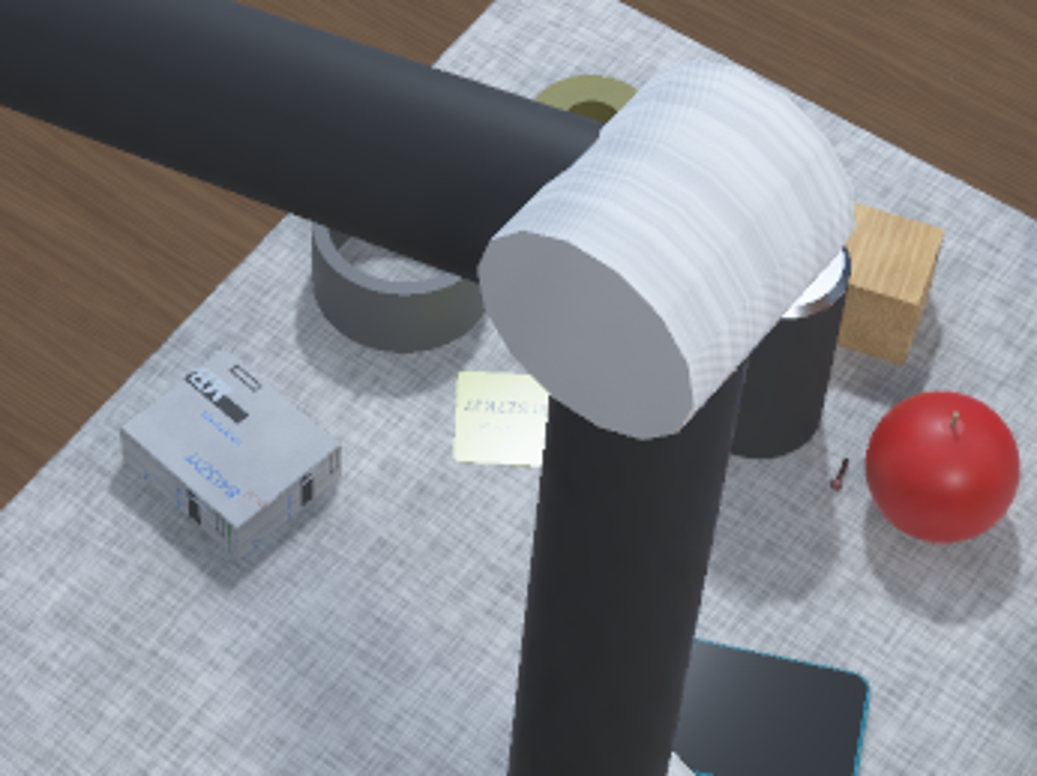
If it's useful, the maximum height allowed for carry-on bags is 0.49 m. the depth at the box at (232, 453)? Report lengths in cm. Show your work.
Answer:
True span ≈ 8.6 cm
Endpoints: (165, 394), (299, 510)
Apparent span = √((299 − 165)² + (510 − 394)²) = 177 px
Focal length ≈ 3150 px
Distance from the camera = focal length × true span / apparent span = 3150 × 8.6 / 177 = 153.1 cm
